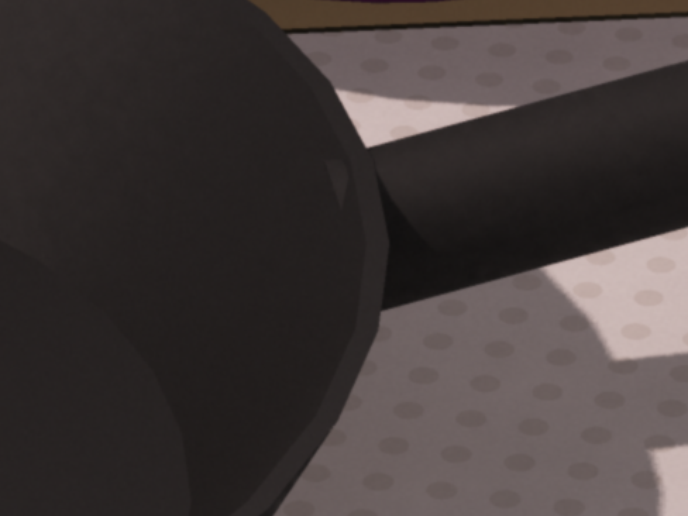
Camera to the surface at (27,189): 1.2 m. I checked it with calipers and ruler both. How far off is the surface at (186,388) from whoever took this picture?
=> 1.15 m from the camera.
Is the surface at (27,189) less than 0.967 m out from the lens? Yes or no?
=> No.
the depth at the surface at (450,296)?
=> That's 1.195 m.
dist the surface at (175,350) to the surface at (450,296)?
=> It comes to 0.064 m.
